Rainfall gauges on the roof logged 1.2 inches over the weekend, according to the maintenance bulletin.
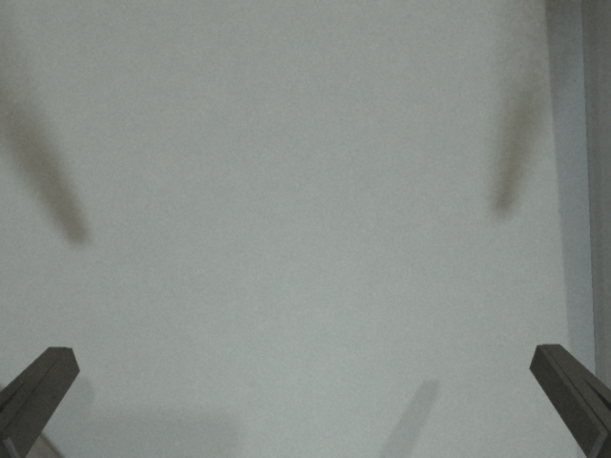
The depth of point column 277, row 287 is 4.1 inches.
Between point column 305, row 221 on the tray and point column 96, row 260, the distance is 2 inches.
